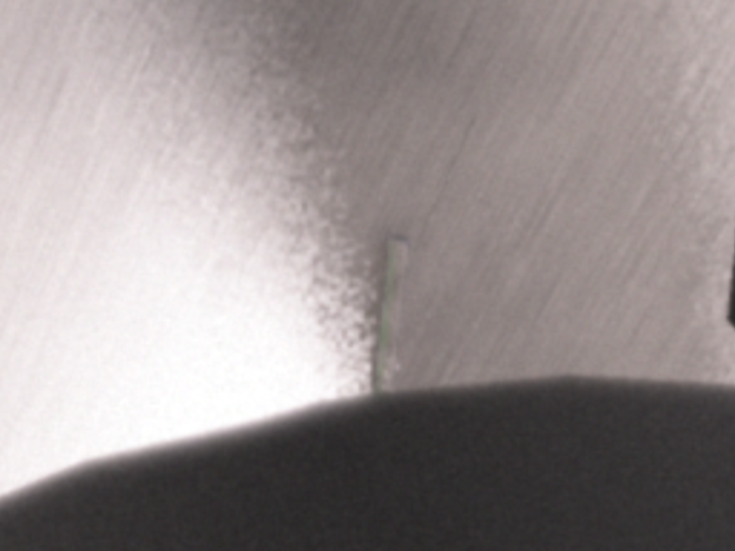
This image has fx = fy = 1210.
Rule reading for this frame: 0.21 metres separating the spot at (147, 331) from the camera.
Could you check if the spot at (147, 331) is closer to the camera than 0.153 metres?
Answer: no
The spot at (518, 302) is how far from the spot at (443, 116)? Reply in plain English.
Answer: The segment joining the spot at (443, 116) and the spot at (518, 302) has a length of 0.037 metres.
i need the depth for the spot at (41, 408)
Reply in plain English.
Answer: Measured from the camera, the spot at (41, 408) is 0.213 metres away.
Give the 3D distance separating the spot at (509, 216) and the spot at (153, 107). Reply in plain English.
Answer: The segment joining the spot at (509, 216) and the spot at (153, 107) has a length of 0.063 metres.
